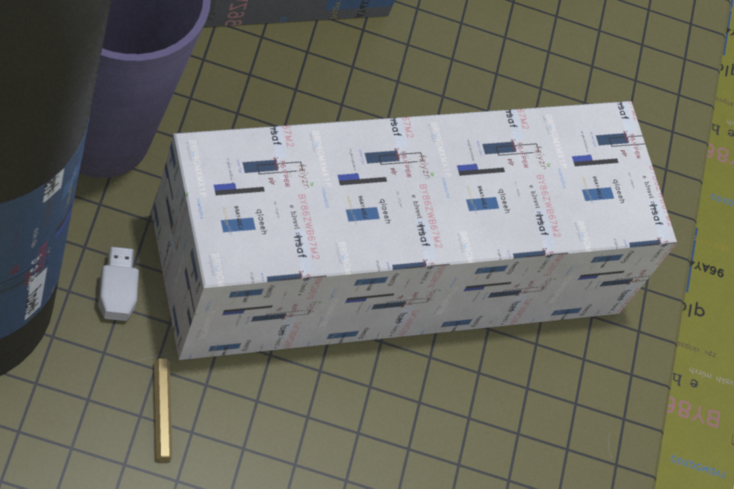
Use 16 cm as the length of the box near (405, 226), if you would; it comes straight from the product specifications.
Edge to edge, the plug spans 1.2 cm.
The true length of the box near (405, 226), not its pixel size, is 16 cm.
